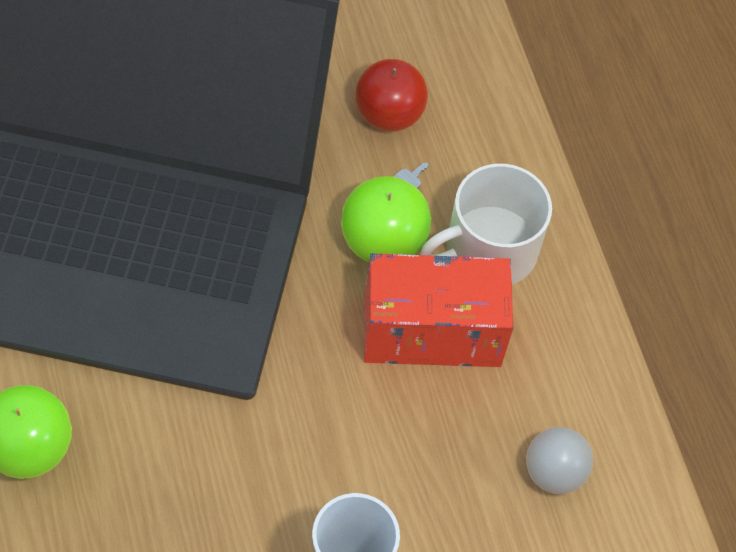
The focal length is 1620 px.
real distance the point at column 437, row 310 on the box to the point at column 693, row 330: 122 cm
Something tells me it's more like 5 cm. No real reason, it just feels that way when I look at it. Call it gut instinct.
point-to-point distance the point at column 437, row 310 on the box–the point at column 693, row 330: 122 cm
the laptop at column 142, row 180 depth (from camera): 150 cm
